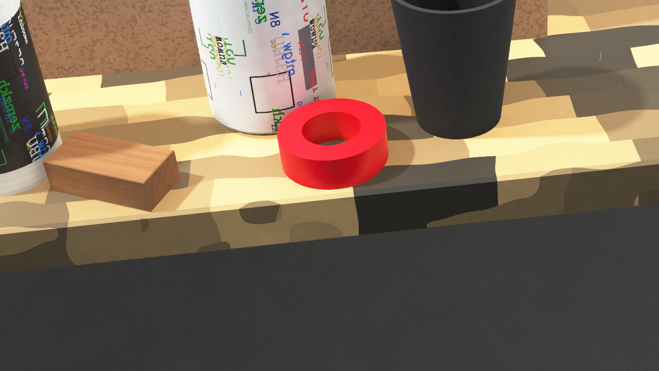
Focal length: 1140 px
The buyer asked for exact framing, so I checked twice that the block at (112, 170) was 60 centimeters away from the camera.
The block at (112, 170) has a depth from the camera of 60 centimeters.
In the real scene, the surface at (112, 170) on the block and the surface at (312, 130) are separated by 11 centimeters, point to point.
